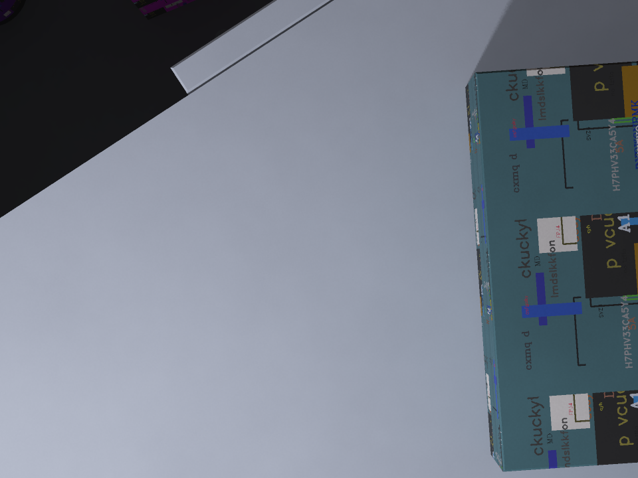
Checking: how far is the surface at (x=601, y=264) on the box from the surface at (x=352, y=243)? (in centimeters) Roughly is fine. Straight line: 12 centimetres.
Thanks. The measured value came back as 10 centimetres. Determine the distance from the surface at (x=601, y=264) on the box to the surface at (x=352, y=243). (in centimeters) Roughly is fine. You said it's 10 centimetres.
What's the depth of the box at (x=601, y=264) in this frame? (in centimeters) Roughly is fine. It's 58 centimetres away.
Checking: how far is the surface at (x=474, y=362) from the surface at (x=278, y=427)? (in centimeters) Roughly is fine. Straight line: 8 centimetres.
